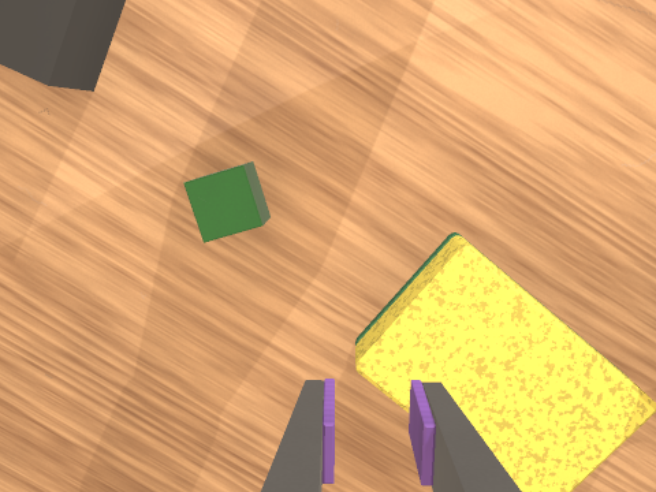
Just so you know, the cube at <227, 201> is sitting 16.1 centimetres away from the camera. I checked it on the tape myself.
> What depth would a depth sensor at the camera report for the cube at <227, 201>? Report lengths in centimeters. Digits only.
16.1
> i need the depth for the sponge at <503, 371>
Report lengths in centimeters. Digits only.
16.2
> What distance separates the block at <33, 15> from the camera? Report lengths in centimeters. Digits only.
14.4
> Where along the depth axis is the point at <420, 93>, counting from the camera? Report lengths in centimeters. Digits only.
17
